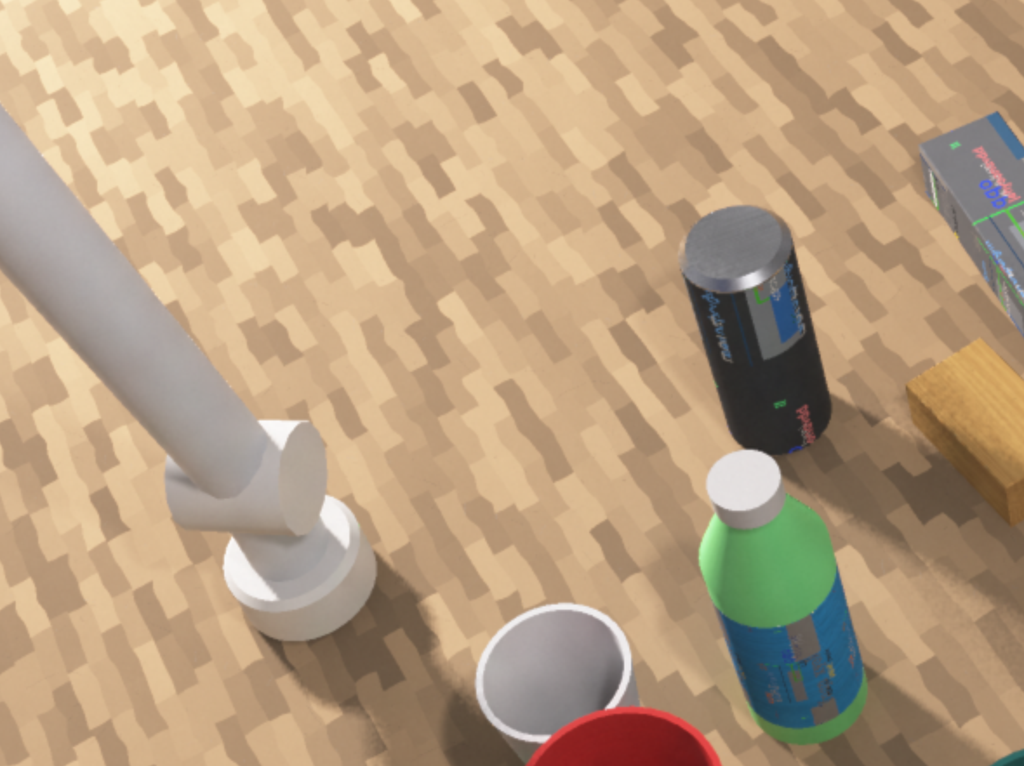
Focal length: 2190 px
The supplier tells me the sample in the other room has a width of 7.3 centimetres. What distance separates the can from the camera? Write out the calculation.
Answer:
Real span ≈ 5.2 cm
Edges: (702, 344), (810, 317)
Apparent span = √((810 − 702)² + (344 − 317)²) = 111 px
Depth = focal length × real span / apparent span = 2190 × 5.2 / 111 = 102.6 cm
